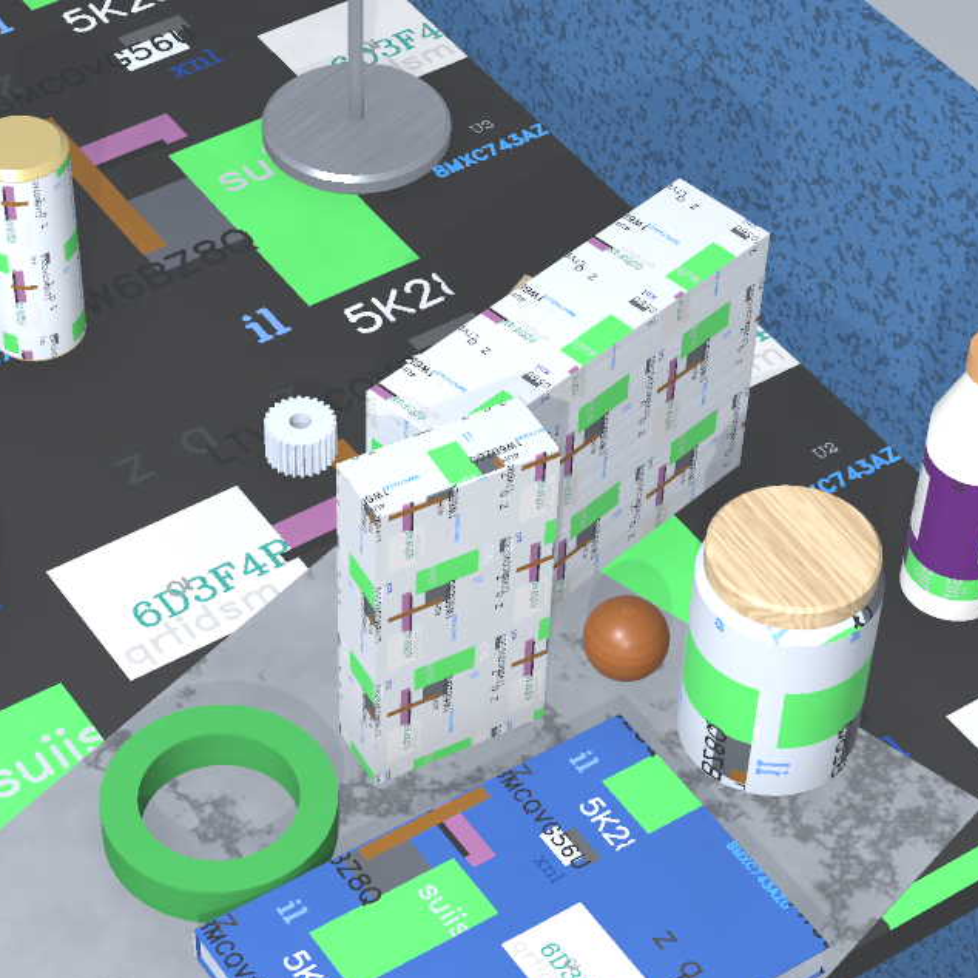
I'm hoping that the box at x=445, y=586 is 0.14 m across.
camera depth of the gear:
1.54 m
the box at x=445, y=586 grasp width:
0.1 m
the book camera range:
1.32 m
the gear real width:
0.04 m
